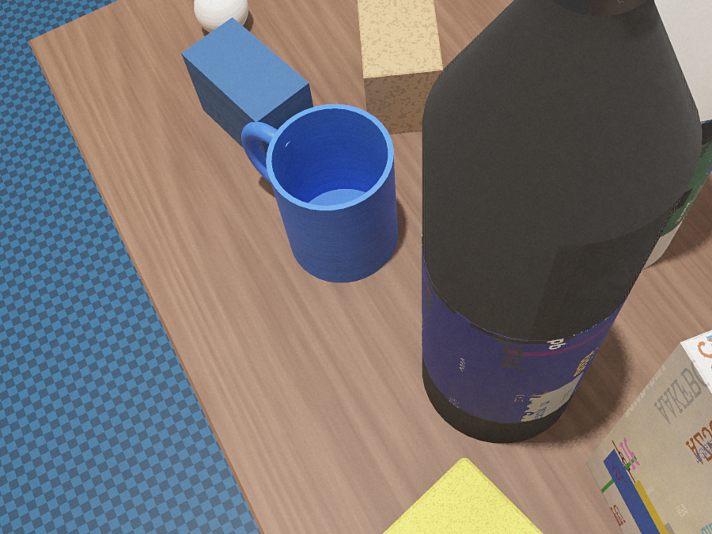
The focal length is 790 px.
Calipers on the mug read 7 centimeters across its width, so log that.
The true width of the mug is 7 centimeters.
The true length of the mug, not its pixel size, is 12 centimeters.
